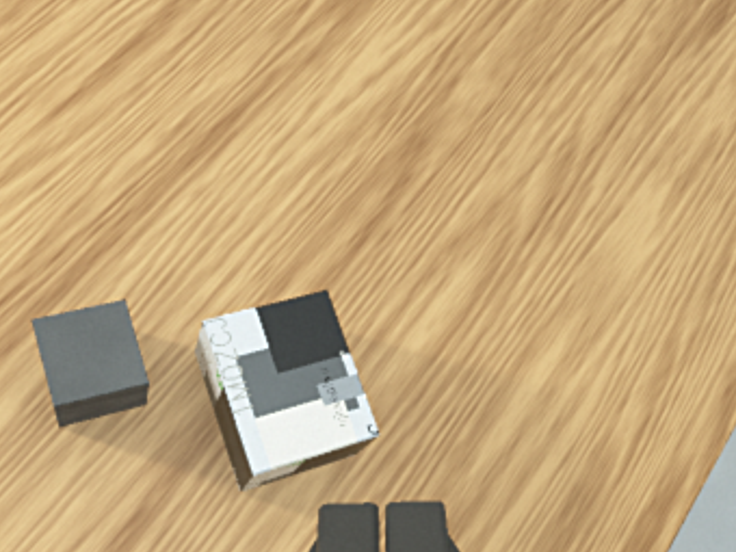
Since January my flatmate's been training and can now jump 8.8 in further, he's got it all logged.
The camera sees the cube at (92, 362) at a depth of 13.6 in.
